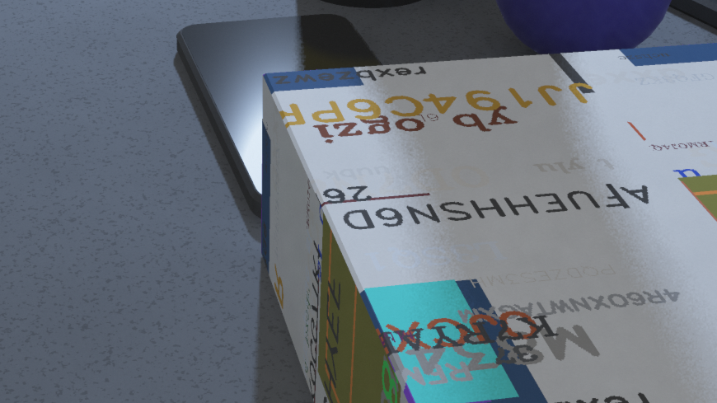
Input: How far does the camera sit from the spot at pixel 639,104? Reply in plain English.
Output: I'd say 15 in.
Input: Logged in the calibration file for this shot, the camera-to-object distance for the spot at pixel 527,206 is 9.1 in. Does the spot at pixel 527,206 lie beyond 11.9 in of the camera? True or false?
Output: False
